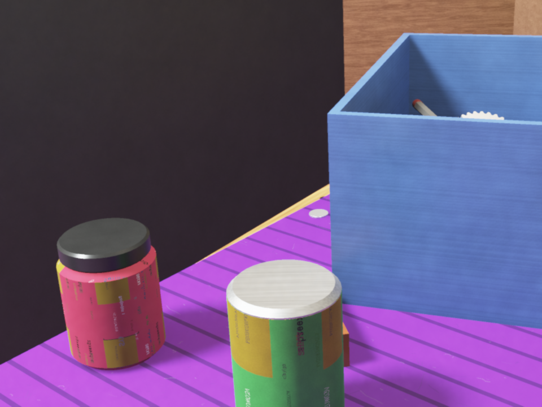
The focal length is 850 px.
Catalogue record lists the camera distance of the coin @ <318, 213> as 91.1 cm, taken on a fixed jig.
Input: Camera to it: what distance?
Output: 91.1 cm
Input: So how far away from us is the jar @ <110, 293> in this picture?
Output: 63 cm
